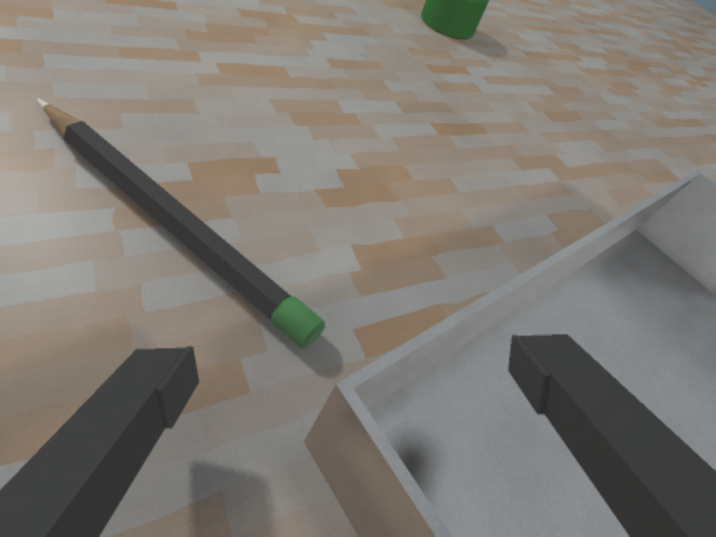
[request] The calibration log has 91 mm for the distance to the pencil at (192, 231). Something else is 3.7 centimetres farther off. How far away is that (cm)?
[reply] 12.8
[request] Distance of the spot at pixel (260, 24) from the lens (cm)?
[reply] 17.6
